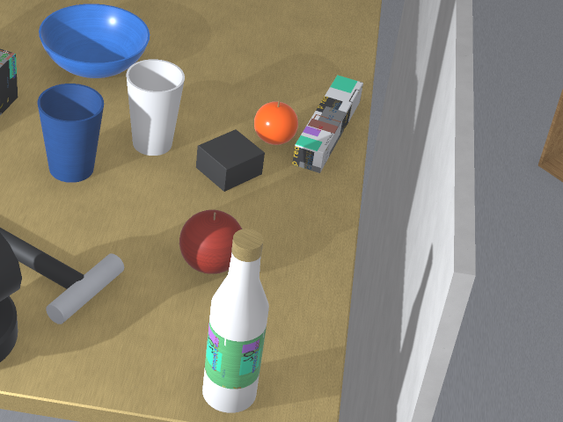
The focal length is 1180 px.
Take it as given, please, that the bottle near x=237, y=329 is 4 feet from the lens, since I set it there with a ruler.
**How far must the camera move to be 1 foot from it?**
Going by the figure you gave, it's 3 feet.

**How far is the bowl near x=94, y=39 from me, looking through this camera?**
The camera is 5.9 feet from the bowl near x=94, y=39.

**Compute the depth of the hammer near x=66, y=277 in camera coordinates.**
4.6 feet.

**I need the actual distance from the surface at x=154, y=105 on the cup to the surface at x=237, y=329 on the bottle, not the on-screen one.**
It comes to 1.5 feet.

